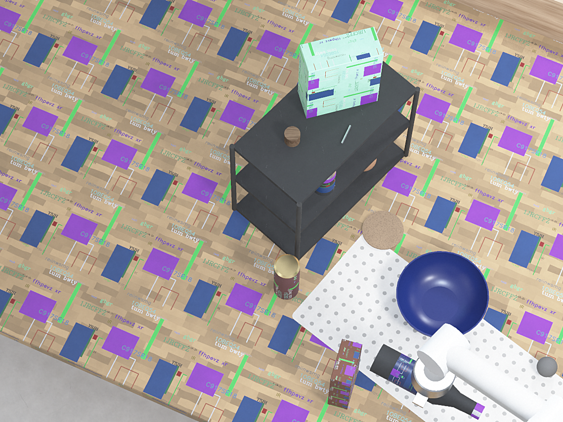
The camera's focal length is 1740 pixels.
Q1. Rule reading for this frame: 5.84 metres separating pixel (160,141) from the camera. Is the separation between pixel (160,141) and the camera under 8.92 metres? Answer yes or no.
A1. yes

